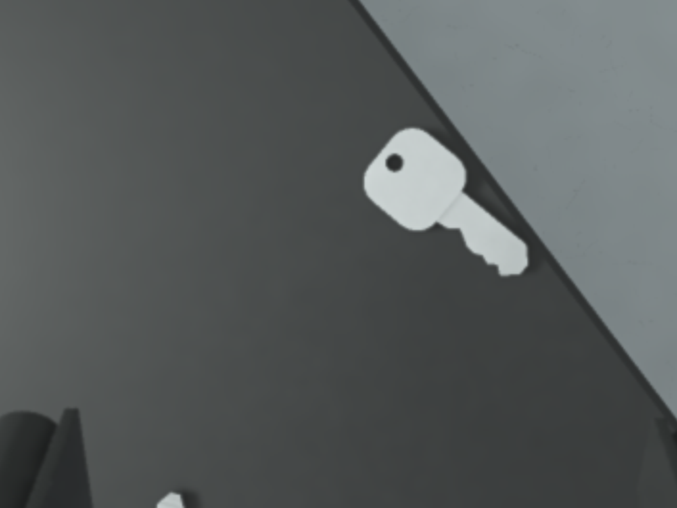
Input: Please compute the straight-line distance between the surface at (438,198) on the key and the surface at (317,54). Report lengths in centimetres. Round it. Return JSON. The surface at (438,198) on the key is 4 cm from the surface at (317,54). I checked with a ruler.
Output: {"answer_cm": 4}
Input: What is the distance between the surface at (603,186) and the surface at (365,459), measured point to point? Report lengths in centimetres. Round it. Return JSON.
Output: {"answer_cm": 66}
